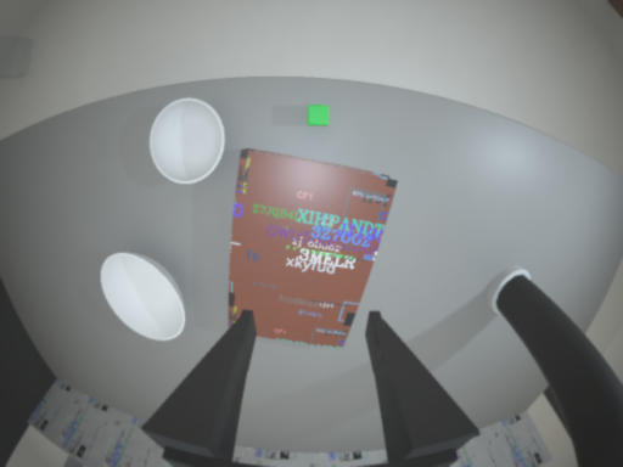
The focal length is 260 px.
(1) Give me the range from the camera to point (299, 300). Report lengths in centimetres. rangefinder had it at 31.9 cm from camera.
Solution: 31.9 centimetres
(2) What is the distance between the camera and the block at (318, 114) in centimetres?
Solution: 24.6 centimetres
